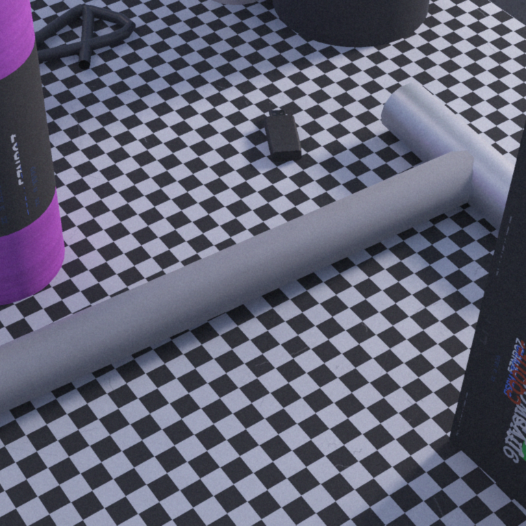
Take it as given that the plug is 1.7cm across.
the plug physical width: 1.7cm
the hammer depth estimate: 53.4cm
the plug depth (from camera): 63cm
